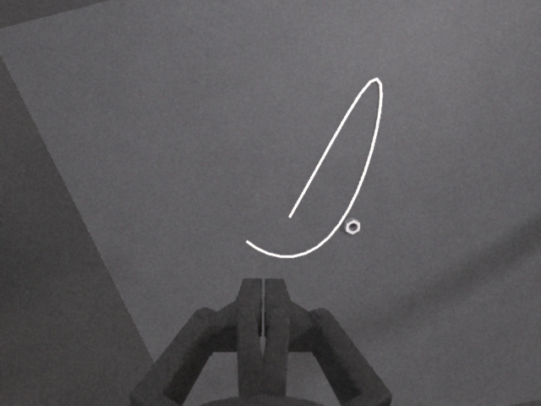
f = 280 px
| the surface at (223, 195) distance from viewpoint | 14.9 inches |
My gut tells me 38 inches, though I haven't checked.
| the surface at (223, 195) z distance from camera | 14.9 inches |
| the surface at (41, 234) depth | 52 inches |
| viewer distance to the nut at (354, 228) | 15.6 inches |
